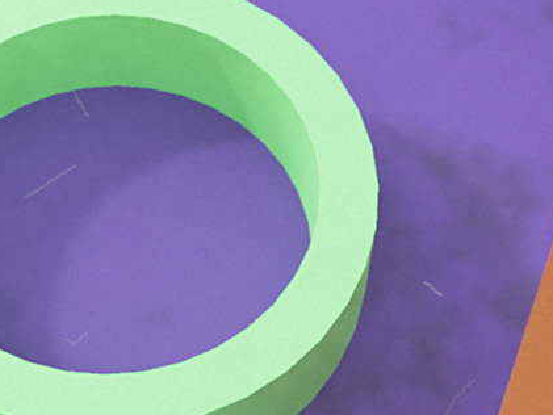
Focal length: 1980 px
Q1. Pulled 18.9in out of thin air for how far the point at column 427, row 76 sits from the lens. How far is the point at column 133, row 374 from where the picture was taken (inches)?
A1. 13.3

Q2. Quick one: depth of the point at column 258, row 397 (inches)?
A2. 13.4

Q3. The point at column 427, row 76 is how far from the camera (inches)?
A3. 15.8

